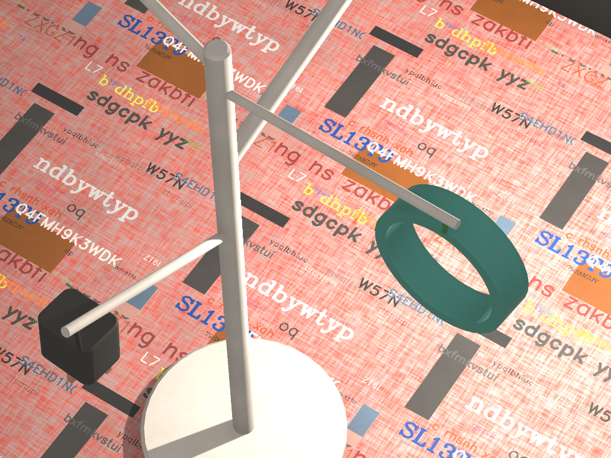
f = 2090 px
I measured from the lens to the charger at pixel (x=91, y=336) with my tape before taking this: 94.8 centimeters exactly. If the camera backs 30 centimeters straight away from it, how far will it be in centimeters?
It works out to 124.8 centimeters.
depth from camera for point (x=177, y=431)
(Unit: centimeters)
The depth is 117.6 centimeters.
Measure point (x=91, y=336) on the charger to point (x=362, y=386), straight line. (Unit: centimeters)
Straight line: 29 centimeters.
